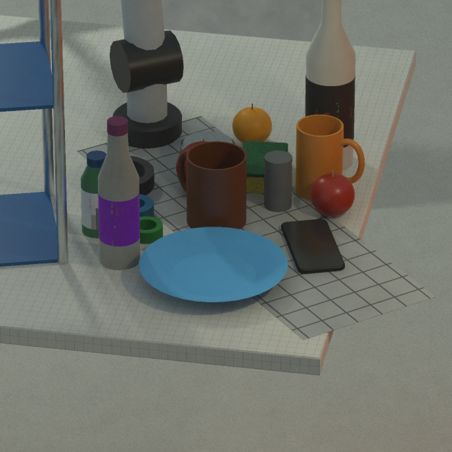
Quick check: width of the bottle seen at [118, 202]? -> 0.06 meters
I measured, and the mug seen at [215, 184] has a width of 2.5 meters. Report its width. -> Roughly 0.1 meters. The 2.5 meters figure must have the wrong number or unit.
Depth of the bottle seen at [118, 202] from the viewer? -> 4.67 meters
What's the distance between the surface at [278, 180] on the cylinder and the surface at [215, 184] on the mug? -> 0.12 meters
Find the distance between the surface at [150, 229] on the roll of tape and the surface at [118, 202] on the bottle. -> 0.14 meters
